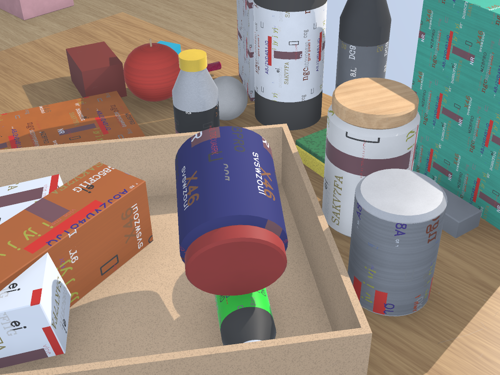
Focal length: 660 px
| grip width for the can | 7.1 centimeters |
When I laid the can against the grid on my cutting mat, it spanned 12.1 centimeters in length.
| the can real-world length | 12.1 centimeters |
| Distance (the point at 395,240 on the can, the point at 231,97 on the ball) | 35.5 centimeters |
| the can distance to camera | 50 centimeters |
